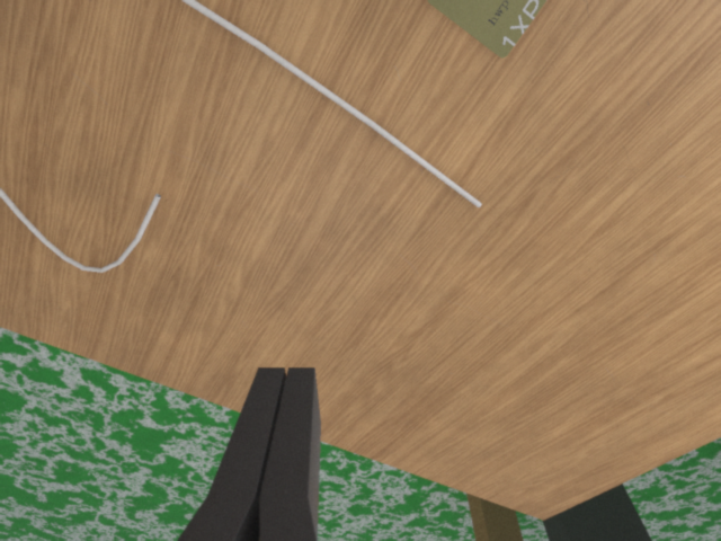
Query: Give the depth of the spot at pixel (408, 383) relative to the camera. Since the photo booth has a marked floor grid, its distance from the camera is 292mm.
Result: 292mm
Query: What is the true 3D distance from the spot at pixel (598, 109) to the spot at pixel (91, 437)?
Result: 2063mm
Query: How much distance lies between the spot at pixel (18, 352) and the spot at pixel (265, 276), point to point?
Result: 1582mm
